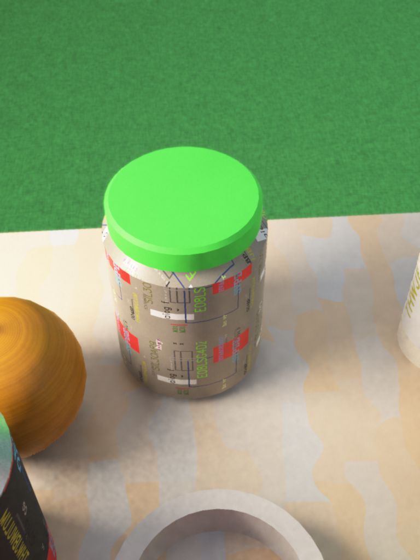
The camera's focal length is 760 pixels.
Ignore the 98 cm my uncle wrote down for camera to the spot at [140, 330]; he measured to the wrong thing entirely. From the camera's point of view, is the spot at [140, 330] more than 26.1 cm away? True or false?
True

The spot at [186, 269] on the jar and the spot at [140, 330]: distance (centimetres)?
Approximately 5.4 cm

